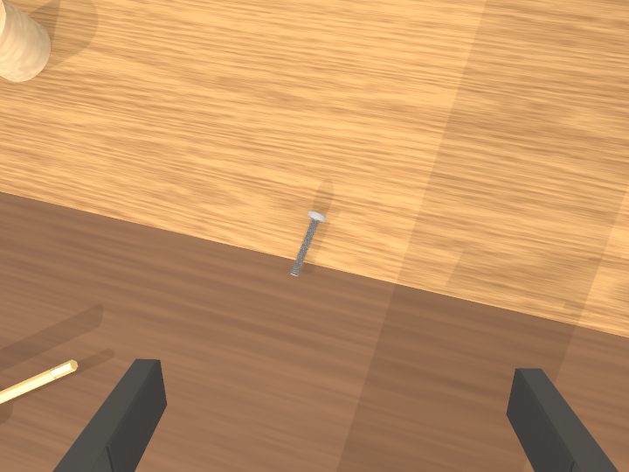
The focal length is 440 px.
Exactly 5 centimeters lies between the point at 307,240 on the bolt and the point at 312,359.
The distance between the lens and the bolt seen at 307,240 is 18 centimeters.
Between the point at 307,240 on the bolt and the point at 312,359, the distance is 5 centimeters.
